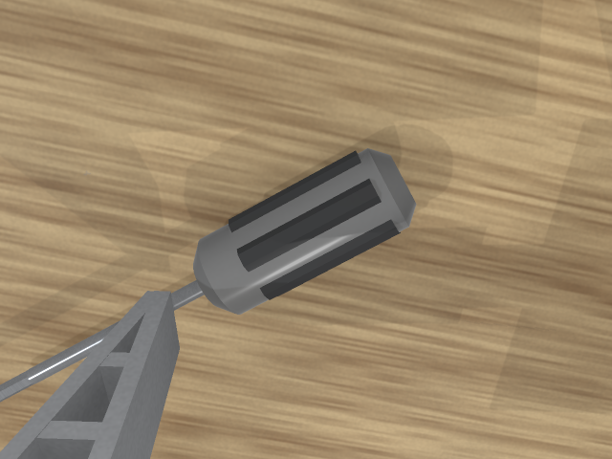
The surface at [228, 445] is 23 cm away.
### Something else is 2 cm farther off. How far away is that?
25 cm

